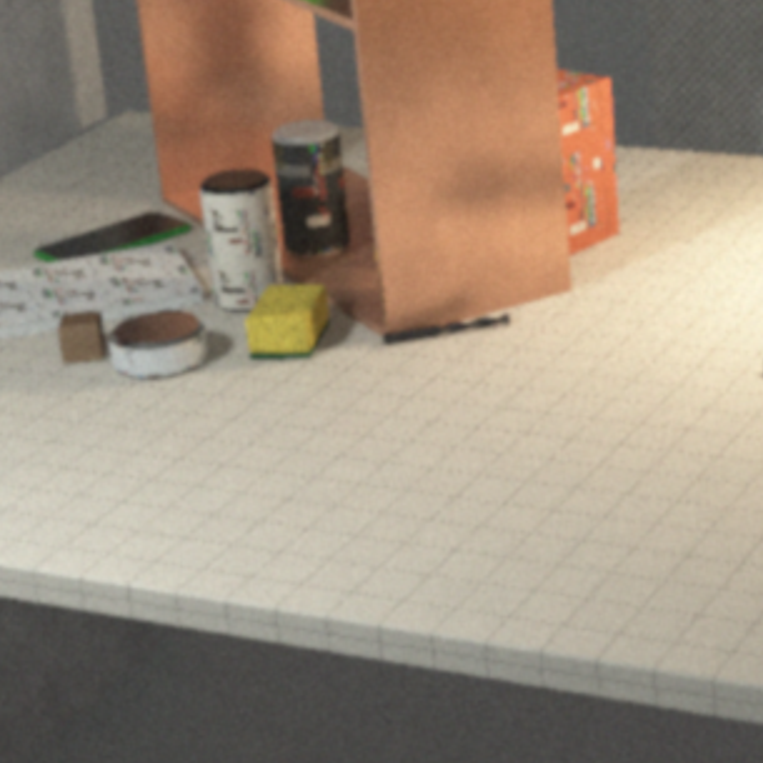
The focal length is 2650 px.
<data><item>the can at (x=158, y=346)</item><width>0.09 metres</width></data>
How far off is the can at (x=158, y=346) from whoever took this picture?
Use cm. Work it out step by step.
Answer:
Physical size ~ 9.0 cm, as given
Edges: (110, 352), (204, 339)
Size in pixels = sqrt((204 - 110)**2 + (352 - 339)**2) = 95 px
Depth = focal length * physical size / size in pixels = 2650 * 9.0 / 95 = 251.1 cm
